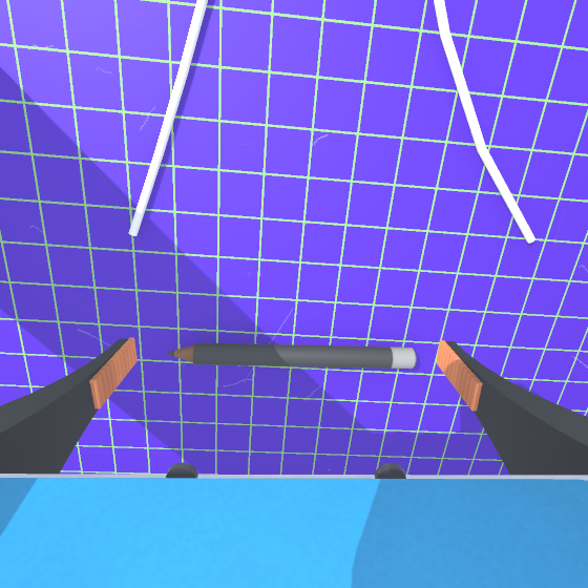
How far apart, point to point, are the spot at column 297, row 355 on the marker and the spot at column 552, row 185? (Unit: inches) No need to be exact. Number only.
6
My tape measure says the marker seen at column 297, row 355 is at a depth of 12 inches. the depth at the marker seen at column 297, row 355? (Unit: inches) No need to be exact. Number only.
12
